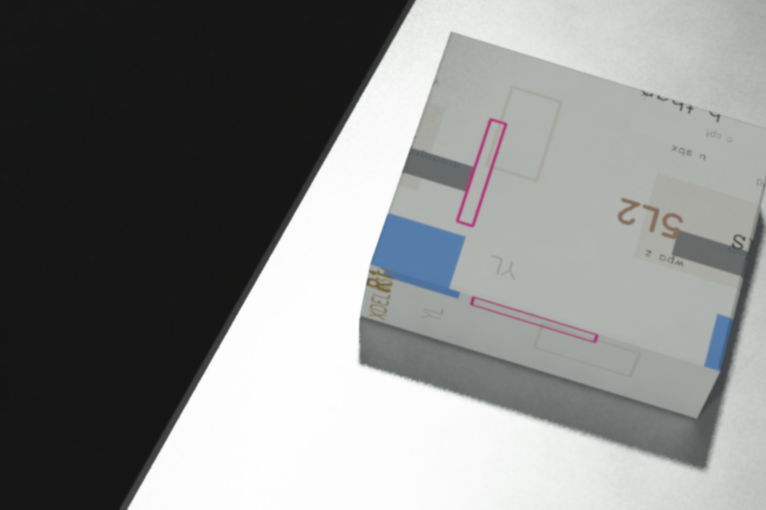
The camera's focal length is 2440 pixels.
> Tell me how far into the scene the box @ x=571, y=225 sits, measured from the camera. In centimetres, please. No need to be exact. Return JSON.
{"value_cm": 56}
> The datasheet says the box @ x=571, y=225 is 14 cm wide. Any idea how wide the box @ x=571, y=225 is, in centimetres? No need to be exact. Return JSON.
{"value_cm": 14}
